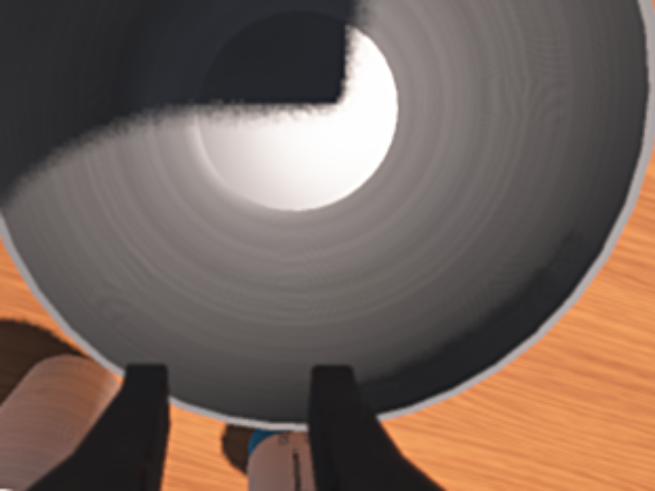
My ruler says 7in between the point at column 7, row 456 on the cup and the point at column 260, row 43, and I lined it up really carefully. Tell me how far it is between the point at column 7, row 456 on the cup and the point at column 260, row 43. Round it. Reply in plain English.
According to the information above, 7in.
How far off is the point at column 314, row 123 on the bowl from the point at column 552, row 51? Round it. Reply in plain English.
3in
